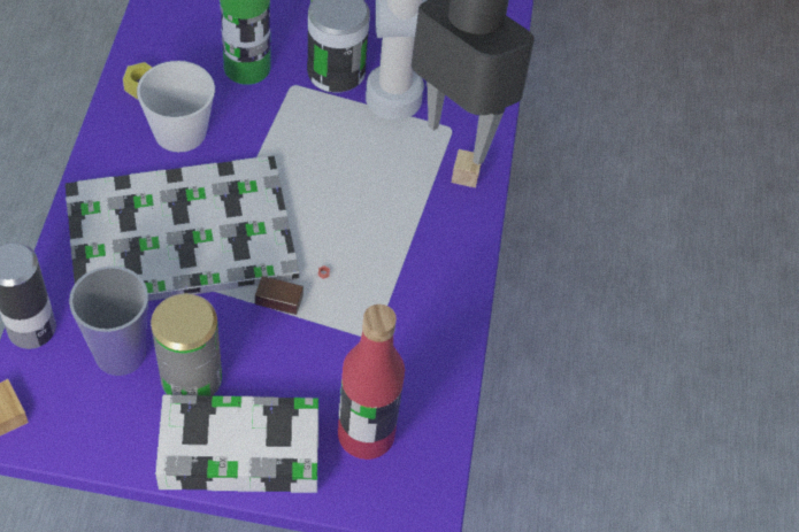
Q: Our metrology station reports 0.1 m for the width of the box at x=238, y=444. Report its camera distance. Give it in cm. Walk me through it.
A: Actual size: about 10.0 cm (your figure)
Opposite edges: (236, 489), (238, 396)
Size in pixels = sqrt((238 - 236)^2 + (489 - 396)^2) = 93 px
Focal length: about 1280 px
Depth = focal length * actual size / size in pixels = 1280 * 10.0 / 93 = 137.6 cm
